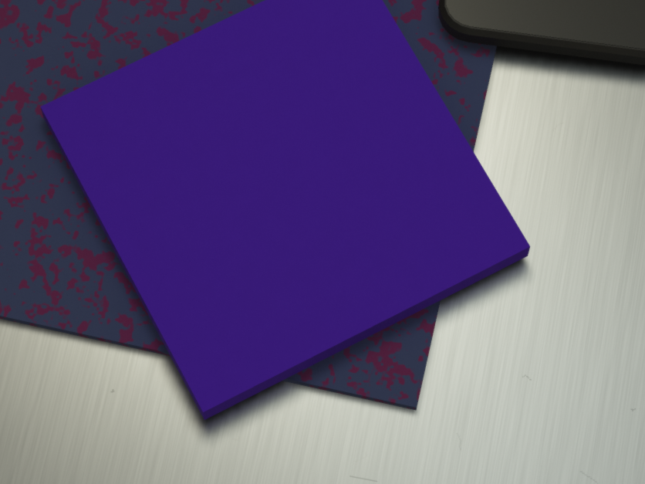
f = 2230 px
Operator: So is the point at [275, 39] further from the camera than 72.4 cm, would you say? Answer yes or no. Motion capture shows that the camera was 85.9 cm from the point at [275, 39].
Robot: Yes
